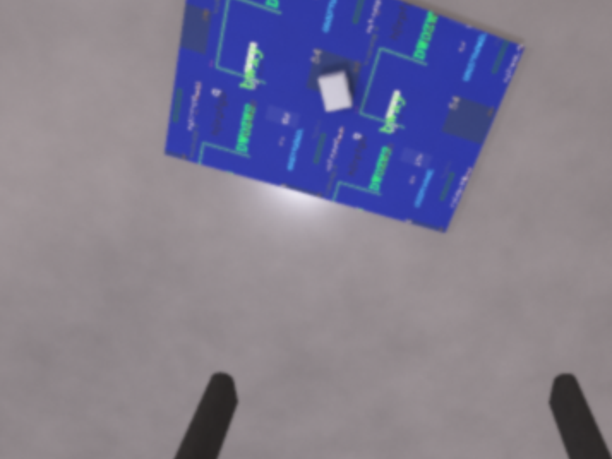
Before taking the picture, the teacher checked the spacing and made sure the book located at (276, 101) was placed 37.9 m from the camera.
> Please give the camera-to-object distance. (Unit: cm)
Roughly 37.9 centimetres. The 37.9 m figure must have the wrong number or unit.
